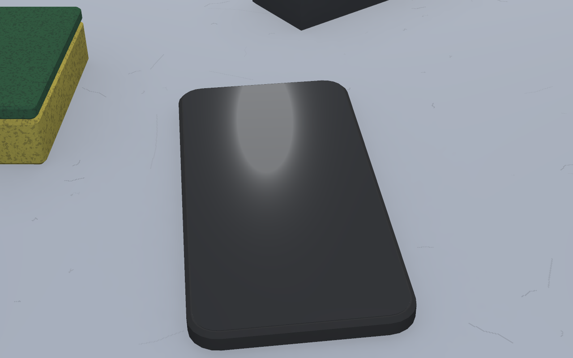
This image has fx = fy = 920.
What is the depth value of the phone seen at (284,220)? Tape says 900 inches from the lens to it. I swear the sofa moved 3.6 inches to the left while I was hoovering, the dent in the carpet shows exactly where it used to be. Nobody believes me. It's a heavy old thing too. It looks closer to 12.8 inches, so I'd double-check that 900 inches.
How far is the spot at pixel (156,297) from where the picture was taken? roughly 12 inches
